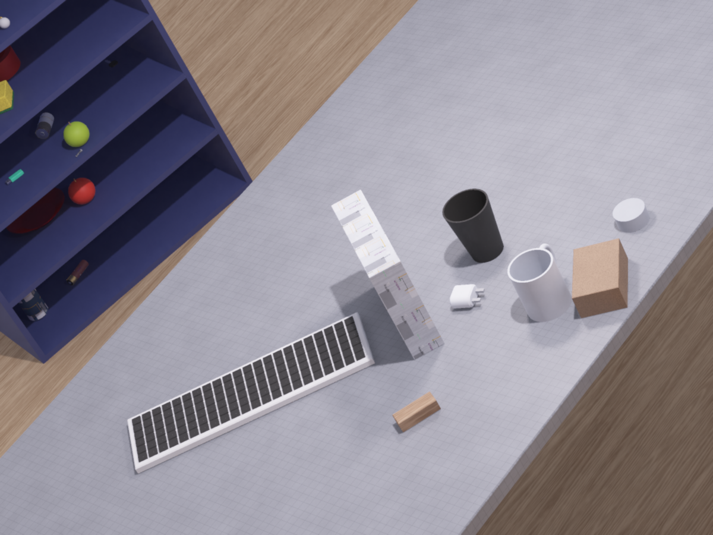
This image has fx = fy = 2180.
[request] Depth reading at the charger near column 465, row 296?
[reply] 11.7 ft
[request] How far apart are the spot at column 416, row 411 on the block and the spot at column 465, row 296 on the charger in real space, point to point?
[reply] 0.8 ft
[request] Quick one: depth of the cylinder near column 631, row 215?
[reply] 11.6 ft
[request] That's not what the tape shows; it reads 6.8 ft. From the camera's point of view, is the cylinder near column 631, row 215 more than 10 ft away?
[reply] No
